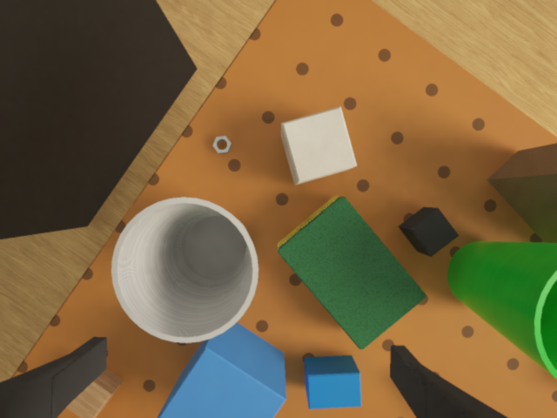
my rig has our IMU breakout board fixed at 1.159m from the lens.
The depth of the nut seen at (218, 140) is 0.25m.
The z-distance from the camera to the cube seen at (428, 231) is 0.233m.
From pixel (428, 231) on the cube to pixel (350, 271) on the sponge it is 0.066m.
